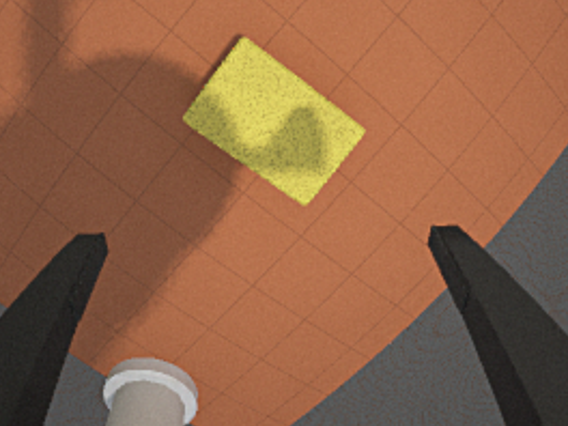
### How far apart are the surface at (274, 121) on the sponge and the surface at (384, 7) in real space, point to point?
About 119 mm

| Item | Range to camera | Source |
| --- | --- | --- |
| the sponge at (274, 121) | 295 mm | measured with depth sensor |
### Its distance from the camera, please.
295 mm

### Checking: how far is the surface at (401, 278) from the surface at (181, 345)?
About 204 mm

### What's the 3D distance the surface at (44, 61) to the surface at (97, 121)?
About 62 mm

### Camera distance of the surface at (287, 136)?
About 300 mm

